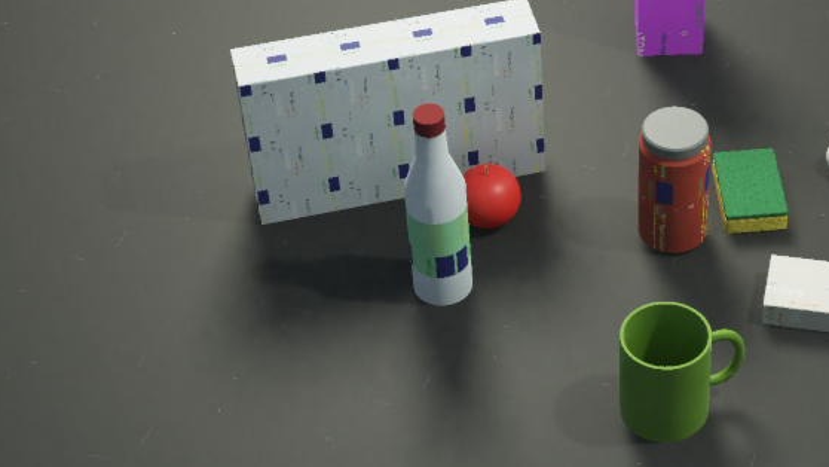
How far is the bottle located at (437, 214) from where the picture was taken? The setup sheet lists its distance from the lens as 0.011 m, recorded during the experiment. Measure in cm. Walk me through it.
0.011 m can't be right, so I'll go by the picture.
Real size ≈ 5.8 cm
Opposite edges: (407, 206), (466, 201)
Apparent size = √((466 - 407)² + (206 - 201)²) = 59 px
Focal length ≈ 2120 px
Depth = focal length × real size / apparent size = 2120 × 5.8 / 59 = 208.4 cm
